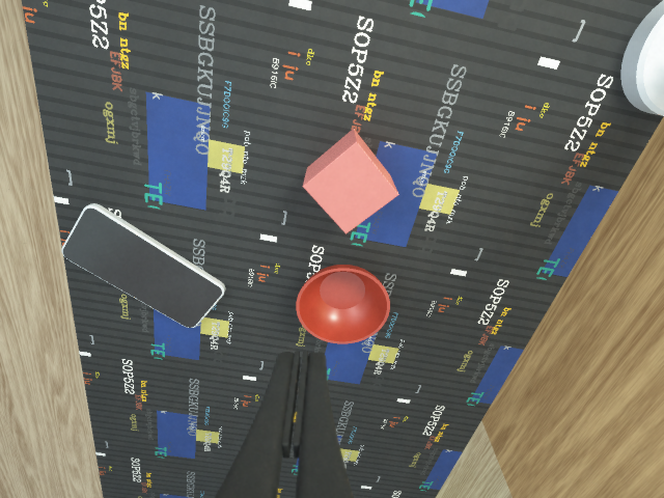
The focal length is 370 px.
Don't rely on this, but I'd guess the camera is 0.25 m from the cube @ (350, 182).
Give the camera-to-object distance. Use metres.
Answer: approx. 0.28 m
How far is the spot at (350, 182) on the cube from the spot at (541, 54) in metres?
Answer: approx. 0.179 m
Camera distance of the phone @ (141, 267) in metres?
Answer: approx. 0.37 m
